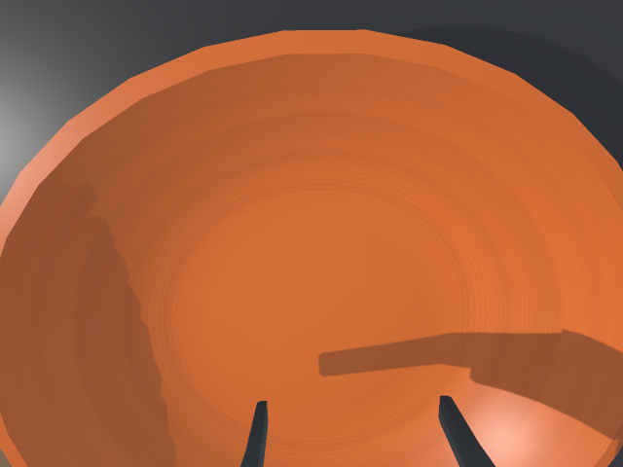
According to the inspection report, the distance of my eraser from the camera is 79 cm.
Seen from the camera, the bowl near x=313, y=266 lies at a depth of 9 cm.
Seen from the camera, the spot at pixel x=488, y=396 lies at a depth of 10 cm.
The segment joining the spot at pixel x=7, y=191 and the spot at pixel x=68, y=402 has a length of 5 cm.
